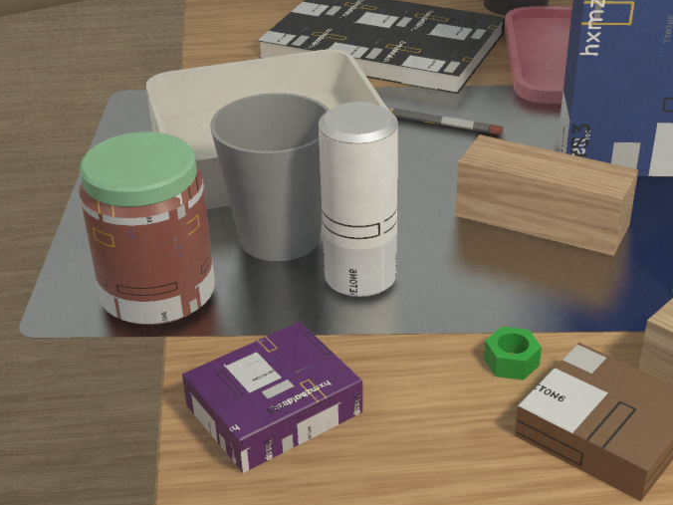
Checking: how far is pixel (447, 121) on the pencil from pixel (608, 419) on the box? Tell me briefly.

Around 40.9 centimetres.

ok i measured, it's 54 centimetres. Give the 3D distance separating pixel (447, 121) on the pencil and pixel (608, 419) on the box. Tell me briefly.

Straight line: 54 centimetres.

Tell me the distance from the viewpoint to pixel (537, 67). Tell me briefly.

Depth: 140.7 centimetres.

